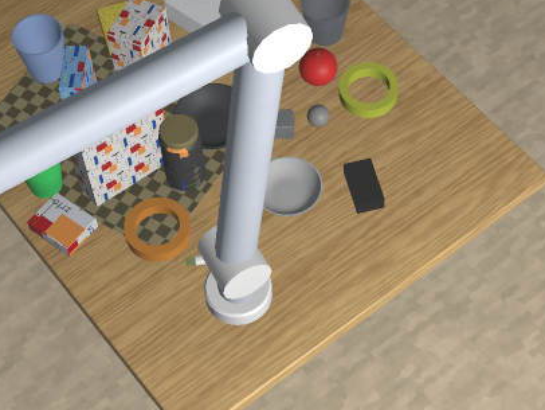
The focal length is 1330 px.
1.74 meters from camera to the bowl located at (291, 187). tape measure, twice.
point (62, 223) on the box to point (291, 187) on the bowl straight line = 0.3 meters
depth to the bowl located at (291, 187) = 1.74 meters
